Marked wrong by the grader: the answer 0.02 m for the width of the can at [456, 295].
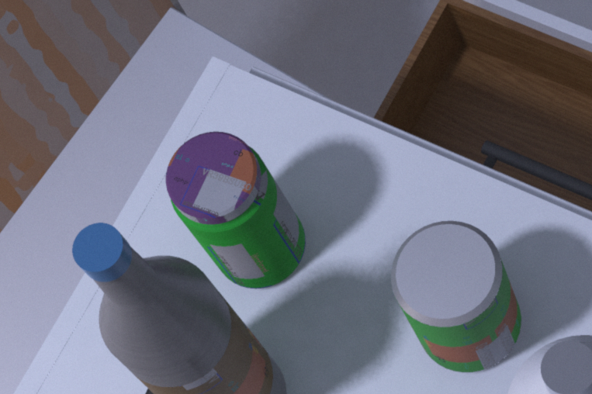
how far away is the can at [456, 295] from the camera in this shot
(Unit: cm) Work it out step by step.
Physical span: about 7.1 cm
Edge pixels: (405, 316), (508, 277)
Apparent span = sqrt((508 - 405)^2 + (316 - 277)^2) = 110 px
Focal length: about 1960 px
Depth = focal length * physical span / apparent span = 1960 * 7.1 / 110 = 126.5 cm
